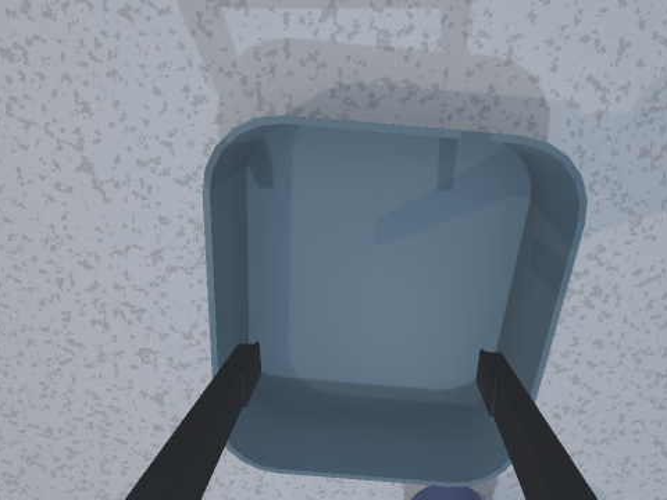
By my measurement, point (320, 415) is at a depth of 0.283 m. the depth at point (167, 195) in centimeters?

25.3

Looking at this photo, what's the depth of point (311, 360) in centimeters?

28

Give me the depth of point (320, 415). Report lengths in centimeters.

28.3

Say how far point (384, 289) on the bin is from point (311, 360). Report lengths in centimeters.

7.7

